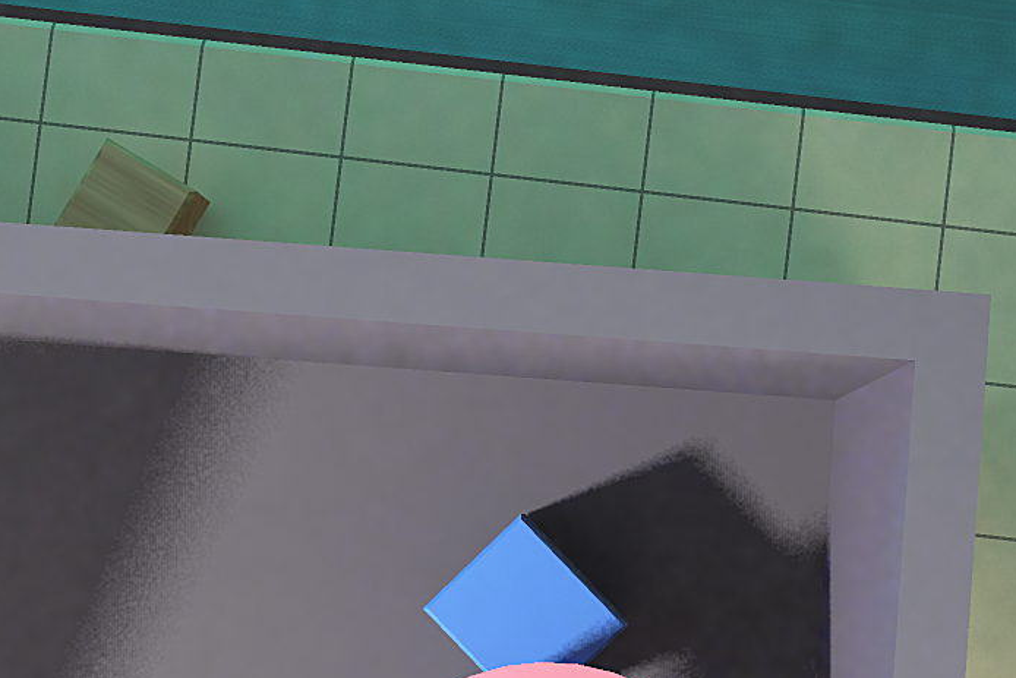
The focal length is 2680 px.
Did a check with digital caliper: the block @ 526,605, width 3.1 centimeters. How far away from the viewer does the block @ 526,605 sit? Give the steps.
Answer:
Real size ≈ 3.1 cm (given)
Opposite edges: (476, 664), (576, 567)
Size in the image = sqrt((576 - 476)^2 + (664 - 567)^2) = 139 px
Distance from the camera = focal length * real size / size in the image = 2680 * 3.1 / 139 = 59.8 cm
